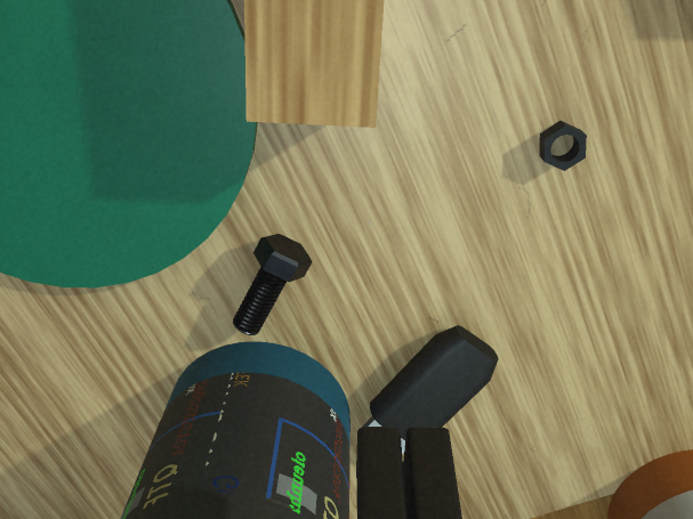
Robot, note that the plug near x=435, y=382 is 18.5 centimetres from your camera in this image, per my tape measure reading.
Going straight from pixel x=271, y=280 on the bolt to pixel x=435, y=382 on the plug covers 5.3 centimetres.
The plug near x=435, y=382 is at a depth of 18.5 centimetres.
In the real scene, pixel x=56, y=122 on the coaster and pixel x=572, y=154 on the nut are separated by 12.3 centimetres, point to point.
